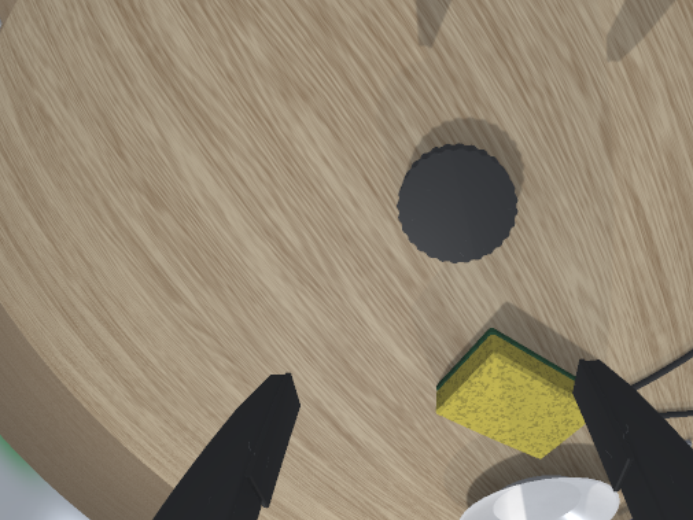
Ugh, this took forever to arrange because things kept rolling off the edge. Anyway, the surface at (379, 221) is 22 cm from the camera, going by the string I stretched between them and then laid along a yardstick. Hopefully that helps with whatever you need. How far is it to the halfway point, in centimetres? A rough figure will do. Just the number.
11
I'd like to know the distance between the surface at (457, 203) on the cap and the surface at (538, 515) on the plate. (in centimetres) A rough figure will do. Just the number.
33
